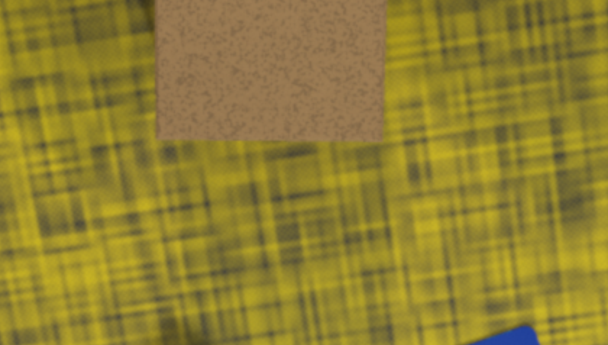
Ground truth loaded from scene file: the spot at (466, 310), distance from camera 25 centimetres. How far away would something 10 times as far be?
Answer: 250 centimetres
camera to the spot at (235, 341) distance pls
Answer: 24.9 centimetres
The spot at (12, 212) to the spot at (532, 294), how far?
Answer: 12.6 centimetres
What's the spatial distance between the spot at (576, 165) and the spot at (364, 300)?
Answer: 5.9 centimetres
